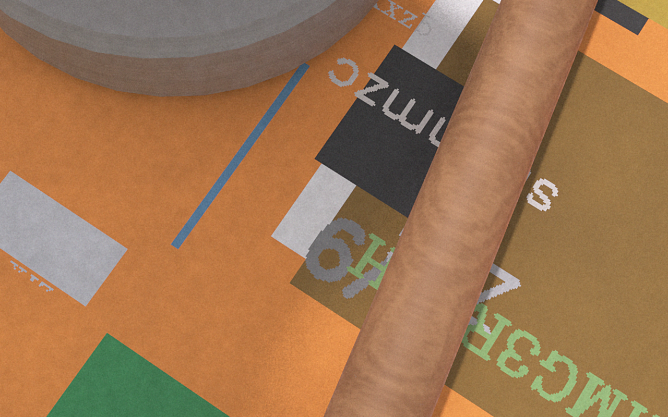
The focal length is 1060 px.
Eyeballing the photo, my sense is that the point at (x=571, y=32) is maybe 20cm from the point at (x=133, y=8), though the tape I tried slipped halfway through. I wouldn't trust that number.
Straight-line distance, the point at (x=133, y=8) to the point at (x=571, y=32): 12cm.
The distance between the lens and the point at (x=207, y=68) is 28cm.
